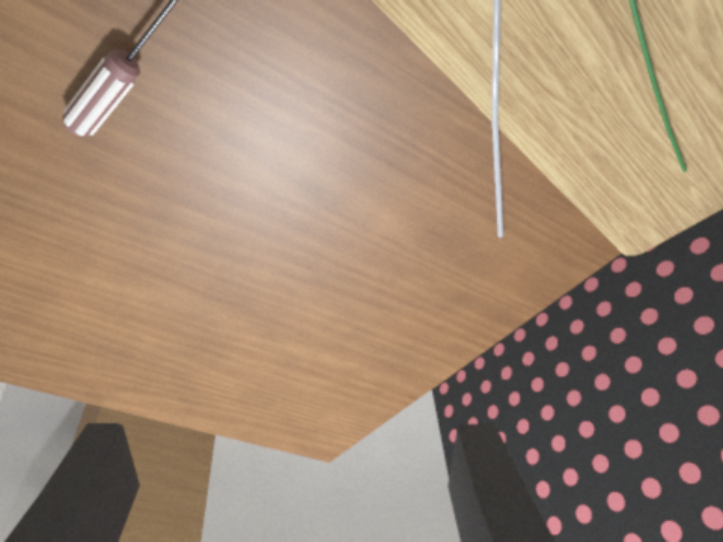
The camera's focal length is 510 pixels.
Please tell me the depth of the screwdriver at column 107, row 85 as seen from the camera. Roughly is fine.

The camera is separated from the screwdriver at column 107, row 85 by 31 centimetres.

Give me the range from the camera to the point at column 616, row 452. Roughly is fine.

The distance between the lens and the point at column 616, row 452 is 68 centimetres.

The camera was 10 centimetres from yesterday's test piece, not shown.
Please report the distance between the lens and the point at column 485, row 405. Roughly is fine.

Along the camera's viewing axis, the point at column 485, row 405 is 89 centimetres out.

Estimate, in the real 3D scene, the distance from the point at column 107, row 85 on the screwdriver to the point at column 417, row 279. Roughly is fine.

Straight-line distance, the point at column 107, row 85 on the screwdriver to the point at column 417, row 279: 30 centimetres.

